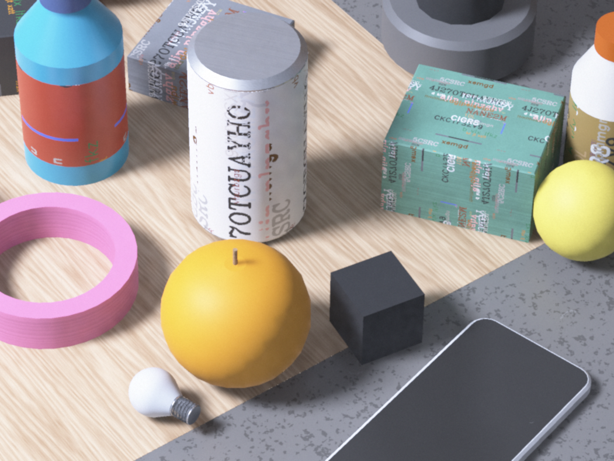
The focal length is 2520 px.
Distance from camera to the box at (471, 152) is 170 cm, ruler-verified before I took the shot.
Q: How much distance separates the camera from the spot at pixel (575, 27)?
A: Around 190 cm.
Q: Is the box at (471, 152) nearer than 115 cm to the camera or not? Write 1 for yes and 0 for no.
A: 0
